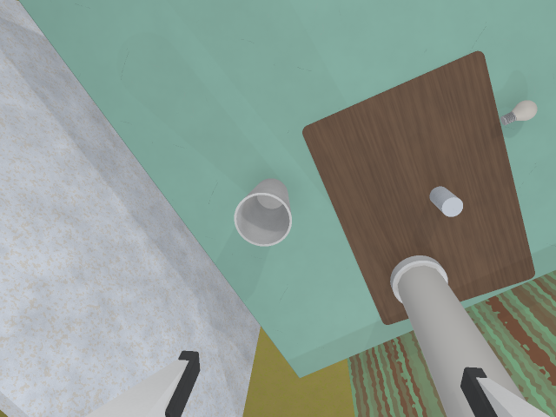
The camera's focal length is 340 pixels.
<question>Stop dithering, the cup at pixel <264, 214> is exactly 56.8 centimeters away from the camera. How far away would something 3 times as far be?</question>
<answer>170.4 centimeters</answer>
